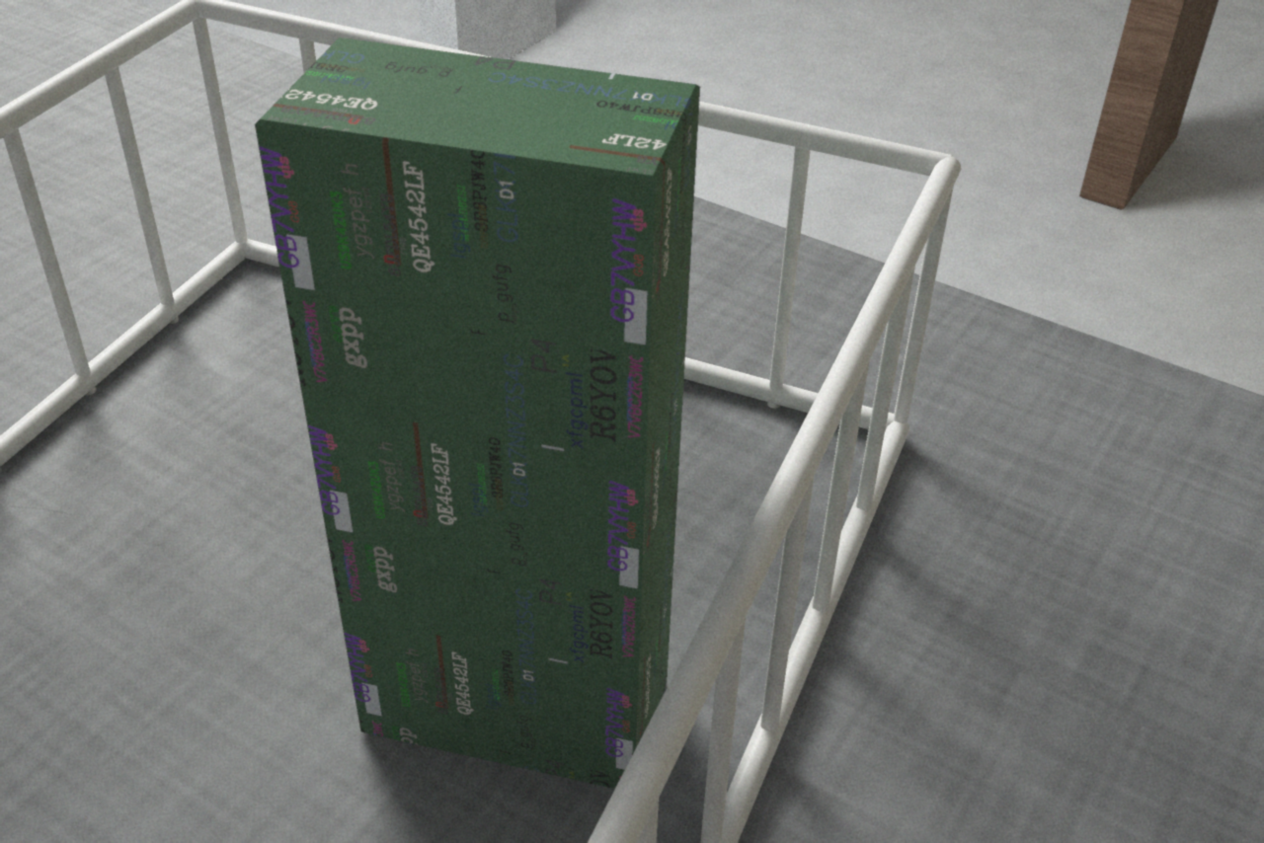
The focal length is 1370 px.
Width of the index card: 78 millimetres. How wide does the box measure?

Looks like 86 millimetres.

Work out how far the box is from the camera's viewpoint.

Its depth is about 289 millimetres.

